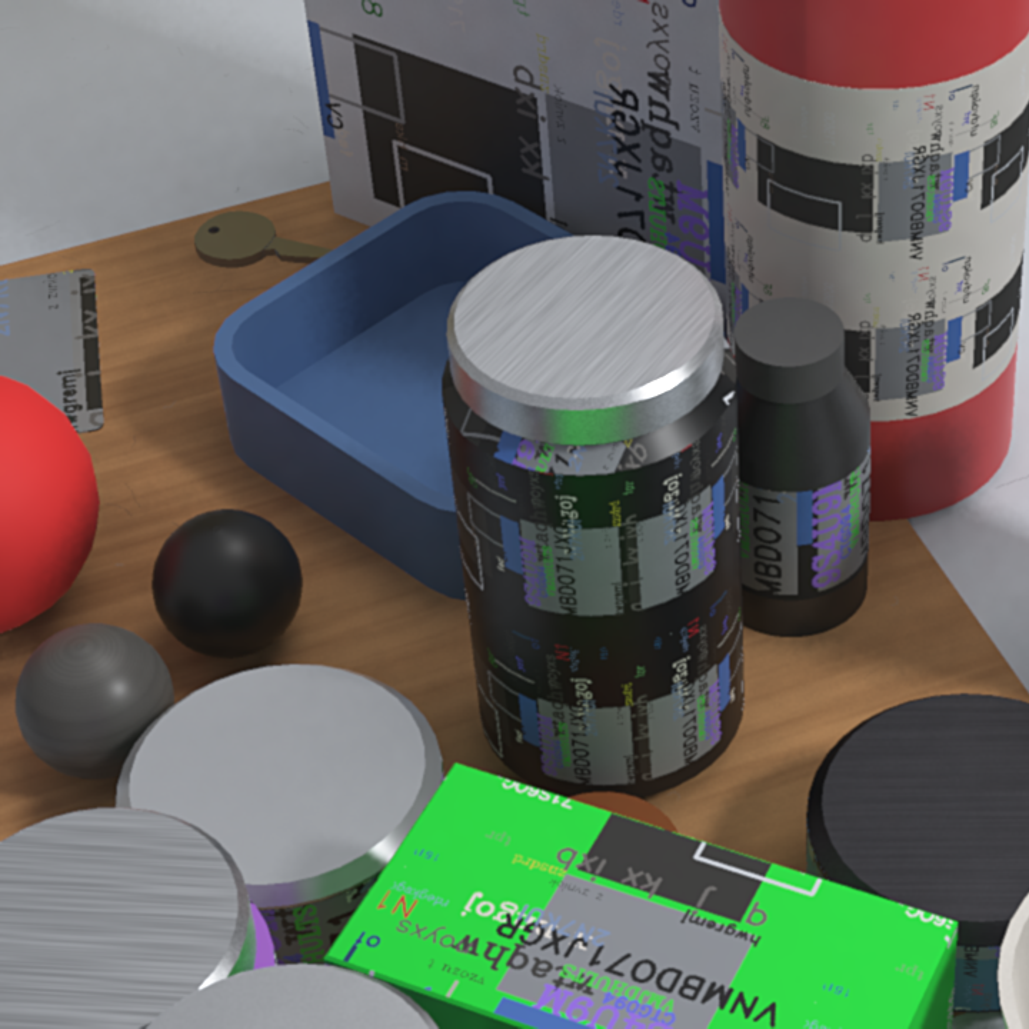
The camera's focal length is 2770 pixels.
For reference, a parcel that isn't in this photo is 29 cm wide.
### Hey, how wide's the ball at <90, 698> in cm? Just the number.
3.8

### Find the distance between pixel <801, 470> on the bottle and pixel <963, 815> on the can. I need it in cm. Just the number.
11.1

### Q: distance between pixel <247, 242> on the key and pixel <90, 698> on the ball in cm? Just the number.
24.9

